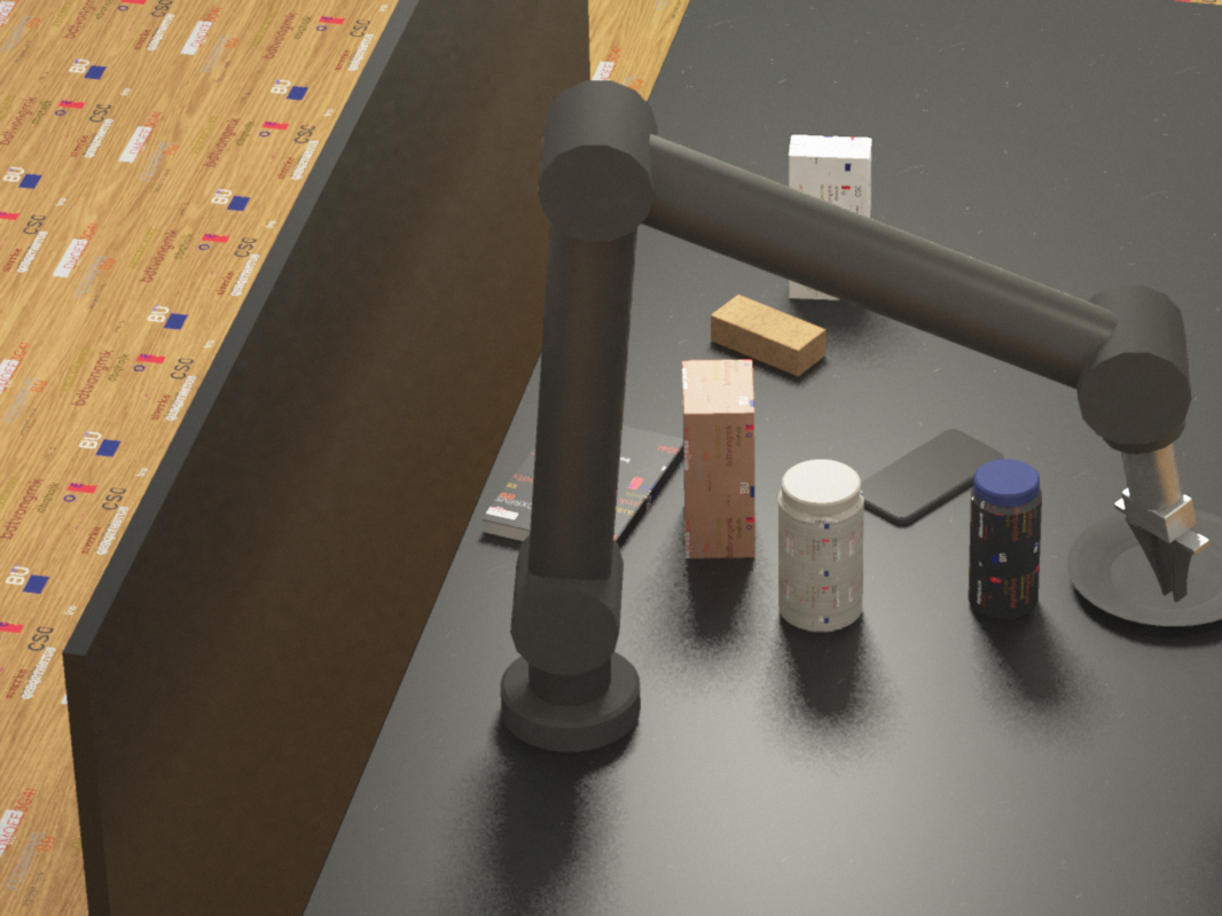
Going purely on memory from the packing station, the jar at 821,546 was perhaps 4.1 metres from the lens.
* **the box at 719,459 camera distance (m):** 4.8
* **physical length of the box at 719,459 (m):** 0.2
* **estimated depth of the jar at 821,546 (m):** 4.7
